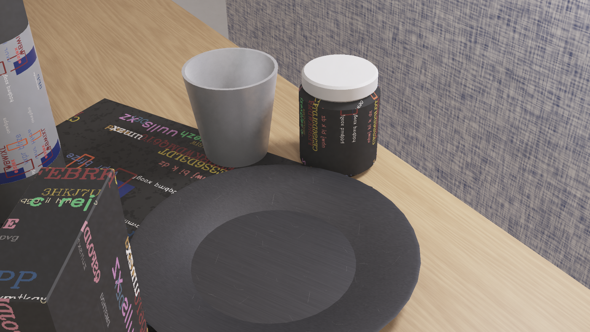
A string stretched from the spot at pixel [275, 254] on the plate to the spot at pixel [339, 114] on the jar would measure 0.132 m.
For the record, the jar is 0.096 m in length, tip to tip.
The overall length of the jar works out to 0.096 m.
